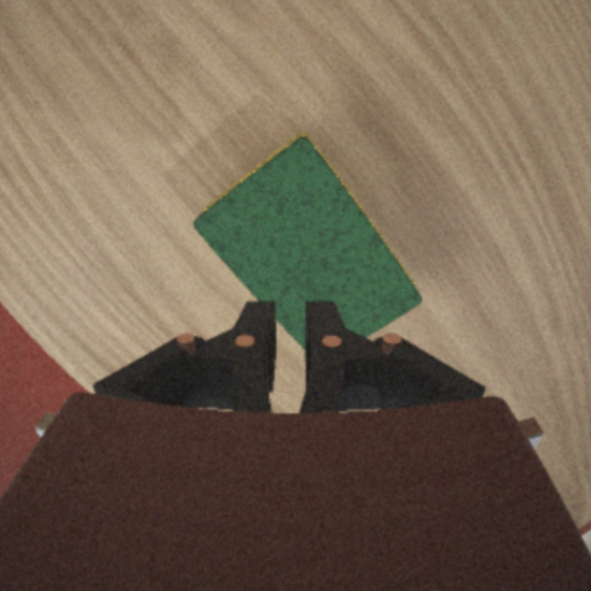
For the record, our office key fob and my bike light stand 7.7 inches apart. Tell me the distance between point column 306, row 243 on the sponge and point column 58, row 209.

6.4 inches.

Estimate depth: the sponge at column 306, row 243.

6.8 inches.

